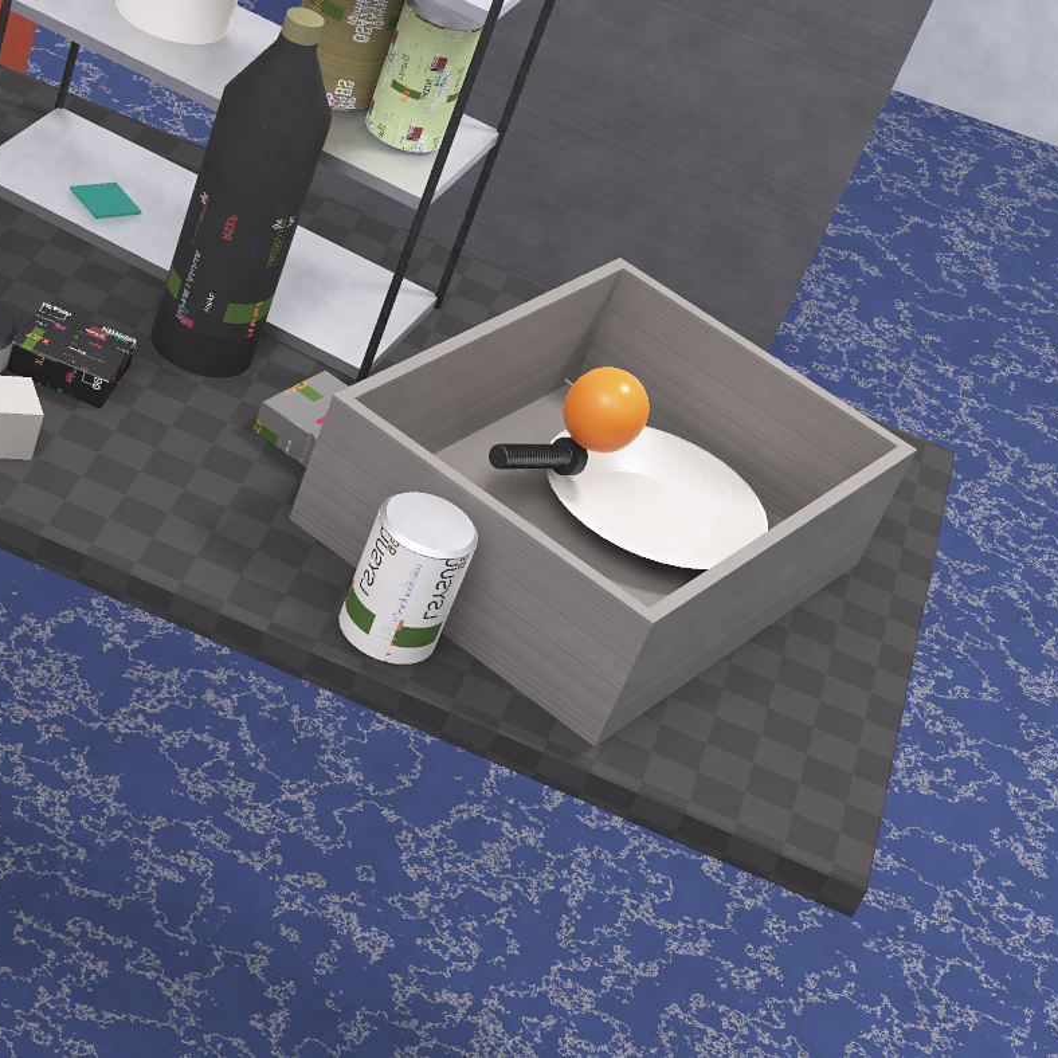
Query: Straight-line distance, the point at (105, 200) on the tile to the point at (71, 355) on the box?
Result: 27 cm
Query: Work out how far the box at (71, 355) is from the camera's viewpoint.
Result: 215 cm
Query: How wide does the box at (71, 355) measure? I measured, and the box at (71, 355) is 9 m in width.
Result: About 9 cm, going by the photo. Is 9 m a typo?
